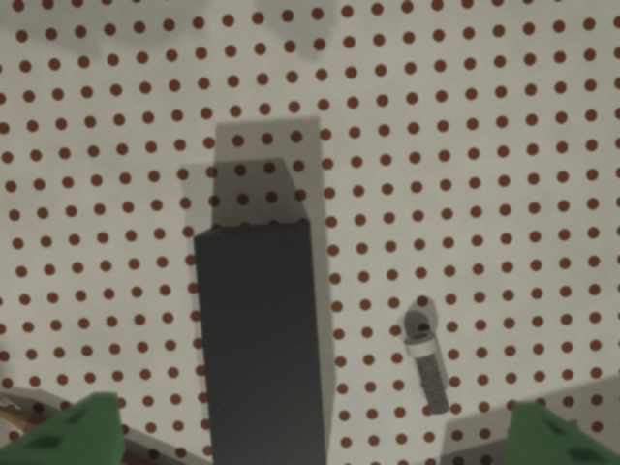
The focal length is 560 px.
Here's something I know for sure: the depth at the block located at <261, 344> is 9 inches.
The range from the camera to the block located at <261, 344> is 9 inches.
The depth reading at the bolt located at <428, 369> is 10 inches.
